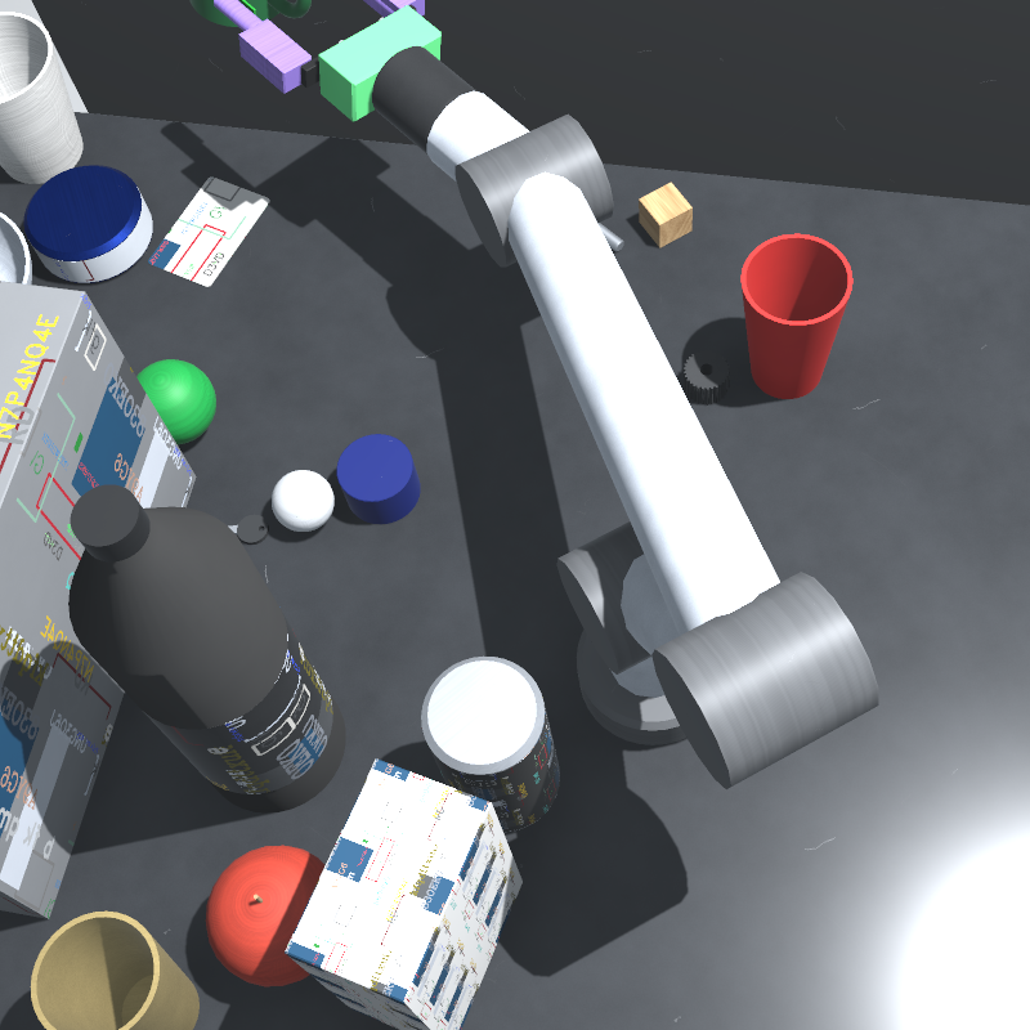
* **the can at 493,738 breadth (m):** 0.063
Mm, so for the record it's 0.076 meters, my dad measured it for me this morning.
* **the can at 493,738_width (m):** 0.076
